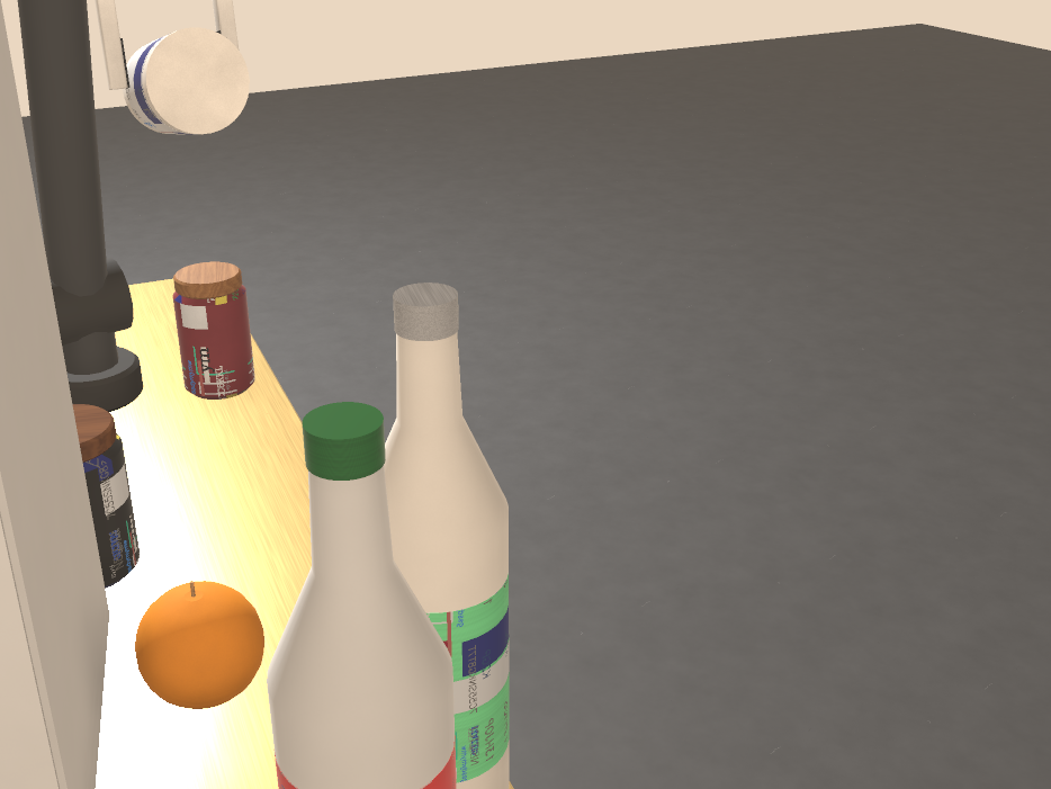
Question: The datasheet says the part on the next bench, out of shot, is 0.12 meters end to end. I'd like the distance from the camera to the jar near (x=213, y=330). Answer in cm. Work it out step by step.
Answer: Real span ≈ 12.9 cm
Edges: (205, 262), (222, 398)
Apparent span = √((222 - 205)² + (398 - 262)²) = 137 px
Focal length ≈ 1200 px
Depth = focal length × real span / apparent span = 1200 × 12.9 / 137 = 113.0 cm
